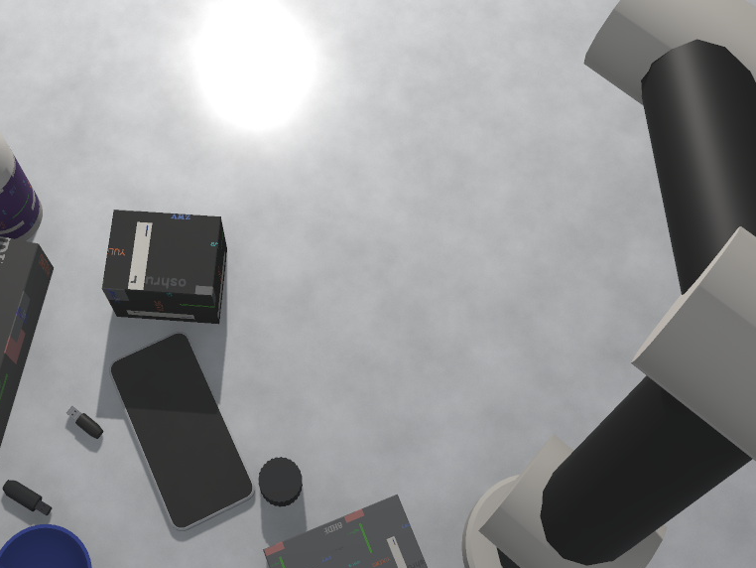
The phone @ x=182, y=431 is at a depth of 1009mm.
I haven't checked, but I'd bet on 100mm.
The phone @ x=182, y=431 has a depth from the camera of 1009mm.
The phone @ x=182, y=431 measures 76mm across.
